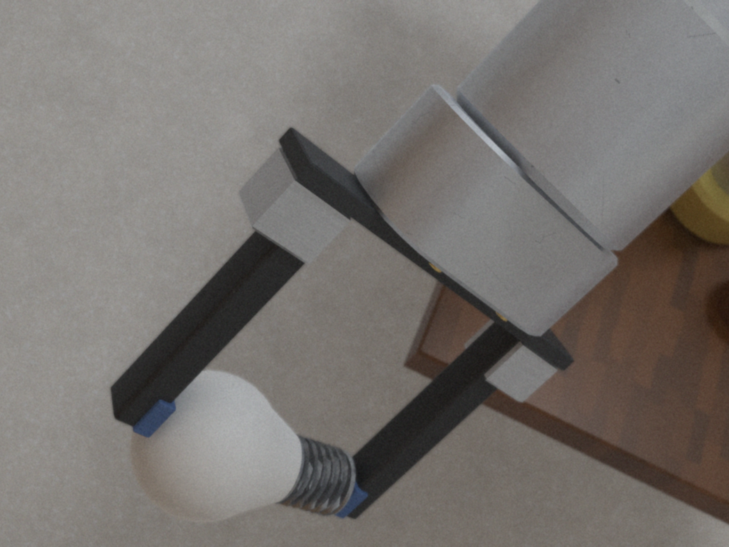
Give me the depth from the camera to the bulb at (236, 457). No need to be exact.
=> 11 inches
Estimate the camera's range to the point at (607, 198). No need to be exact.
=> 9 inches
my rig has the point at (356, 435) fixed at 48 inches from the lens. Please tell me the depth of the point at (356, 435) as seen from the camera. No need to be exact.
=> 48 inches
